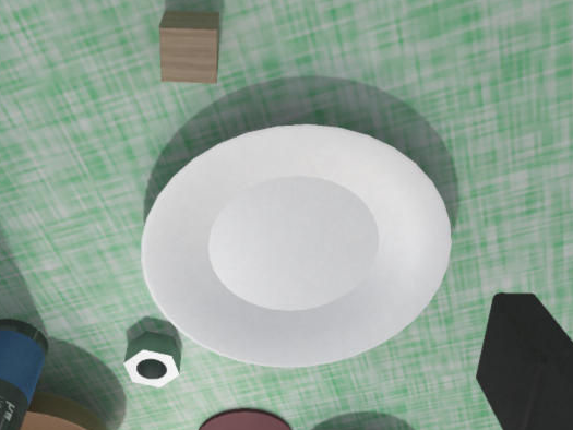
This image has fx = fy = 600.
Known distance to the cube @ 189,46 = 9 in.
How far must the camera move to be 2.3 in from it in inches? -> That would be 6.7 in.
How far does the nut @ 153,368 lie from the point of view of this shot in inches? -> The depth is 13.9 in.
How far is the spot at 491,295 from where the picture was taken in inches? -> The depth is 13.6 in.
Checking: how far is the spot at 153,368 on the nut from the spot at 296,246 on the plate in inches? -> 4.8 in
